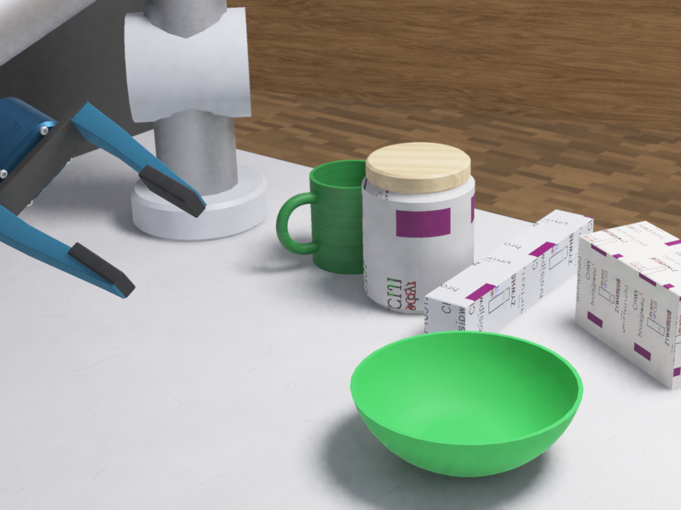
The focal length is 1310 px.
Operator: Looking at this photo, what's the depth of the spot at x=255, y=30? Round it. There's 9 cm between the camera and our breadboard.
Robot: Approximately 384 cm.
